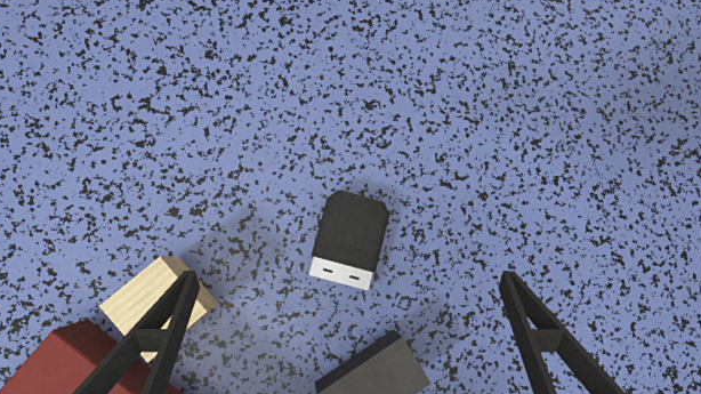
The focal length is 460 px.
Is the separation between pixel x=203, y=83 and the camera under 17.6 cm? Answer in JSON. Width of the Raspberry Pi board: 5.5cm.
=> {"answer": false}
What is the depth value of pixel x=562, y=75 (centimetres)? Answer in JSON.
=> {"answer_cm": 28.6}
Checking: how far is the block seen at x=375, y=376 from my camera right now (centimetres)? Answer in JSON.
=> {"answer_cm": 22.8}
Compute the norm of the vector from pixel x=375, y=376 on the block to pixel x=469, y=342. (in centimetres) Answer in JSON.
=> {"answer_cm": 6.4}
